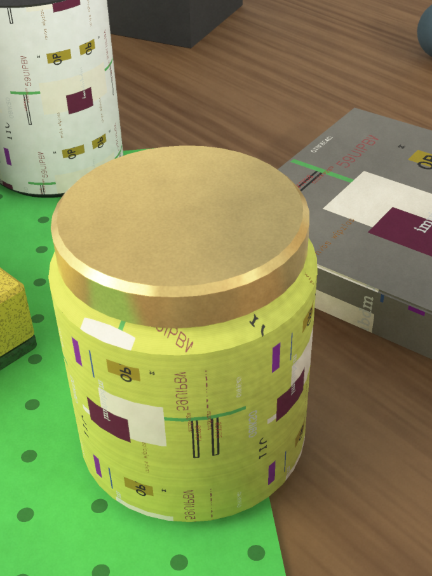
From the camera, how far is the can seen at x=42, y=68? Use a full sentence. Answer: The can seen at x=42, y=68 is at a depth of 383 millimeters.
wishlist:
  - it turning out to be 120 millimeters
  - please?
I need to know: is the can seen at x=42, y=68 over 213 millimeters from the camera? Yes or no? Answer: Yes
